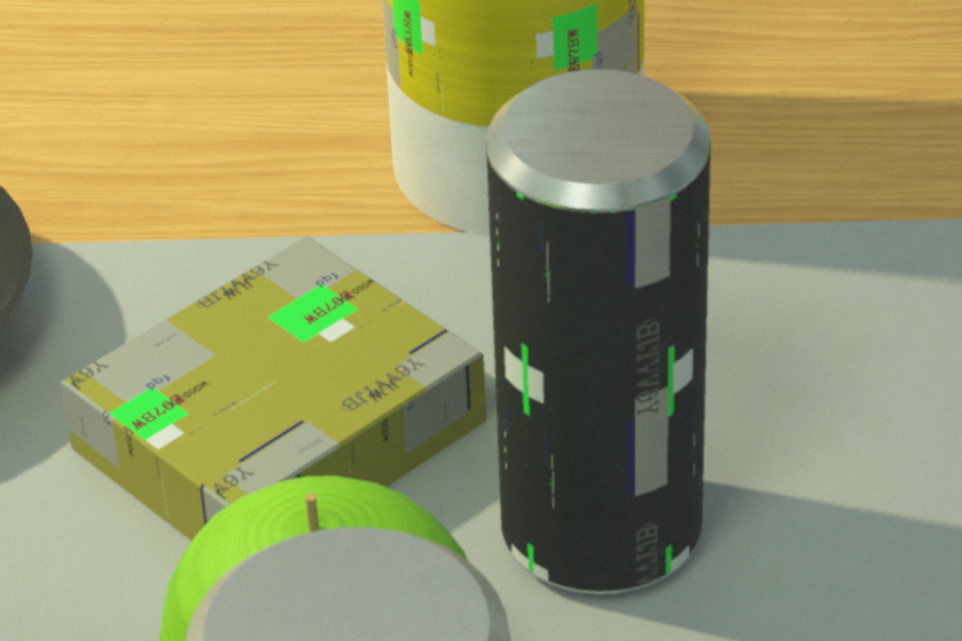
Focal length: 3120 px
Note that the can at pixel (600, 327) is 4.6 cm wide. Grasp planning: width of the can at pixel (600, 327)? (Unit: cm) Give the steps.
True size = 4.6 cm (as stated)
Answer: 4.6 cm
